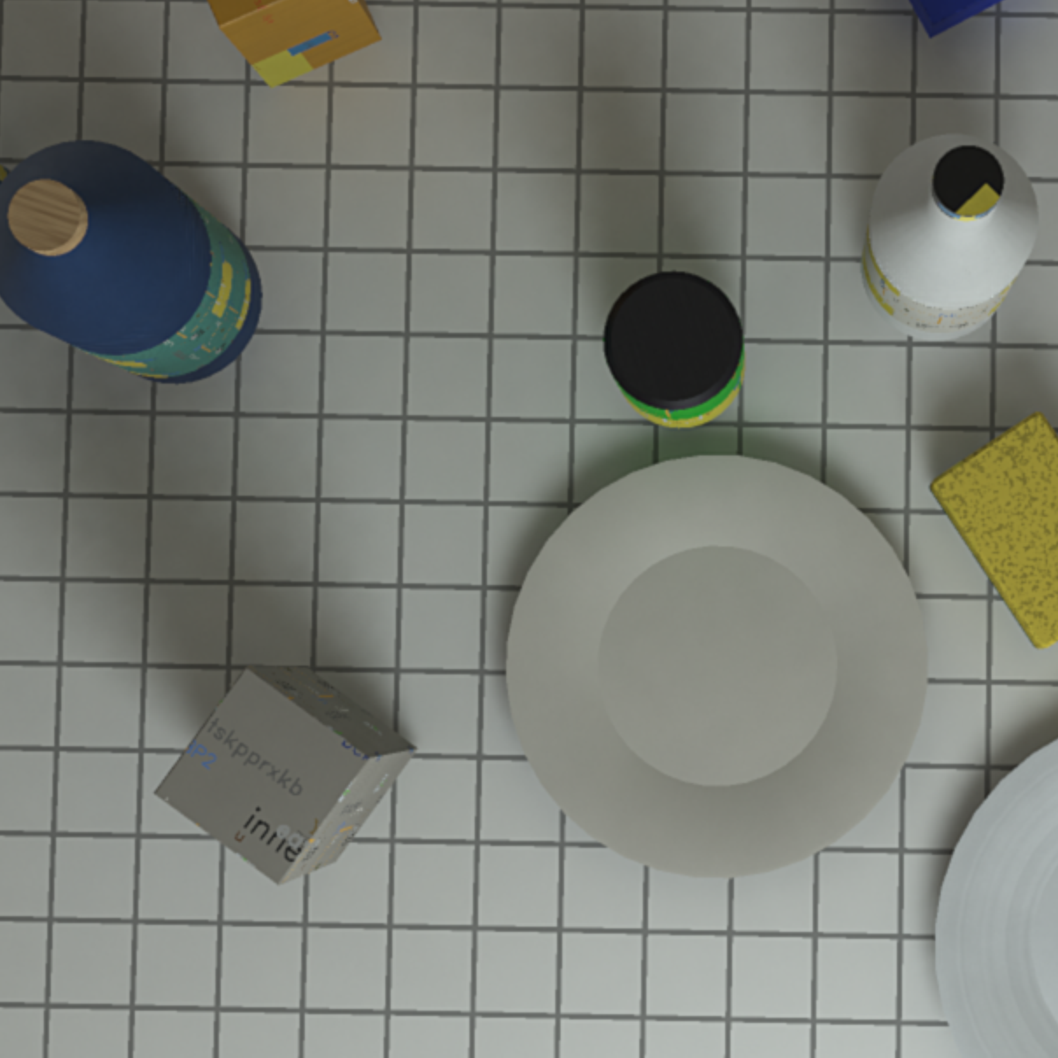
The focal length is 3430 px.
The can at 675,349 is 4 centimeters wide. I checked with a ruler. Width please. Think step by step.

True size = 4.0 cm (your figure)
No estimate is needed, so the answer is 4.0 cm.
